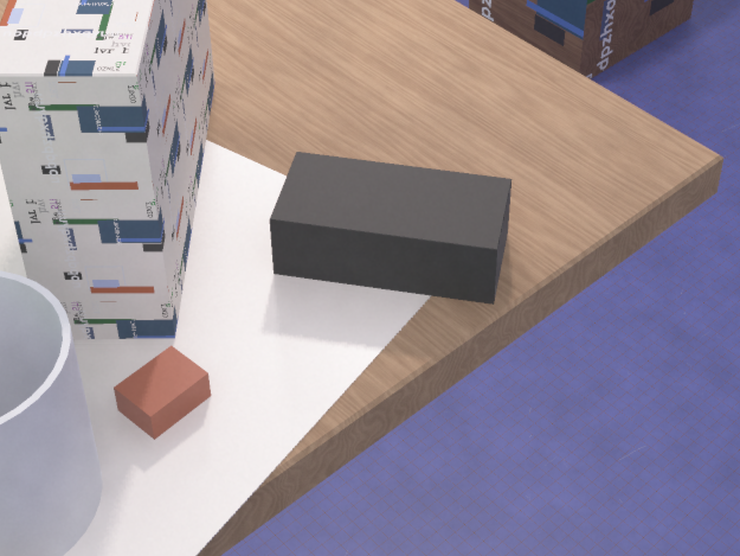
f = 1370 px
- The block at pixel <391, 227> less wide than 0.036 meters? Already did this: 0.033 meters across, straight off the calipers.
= Yes
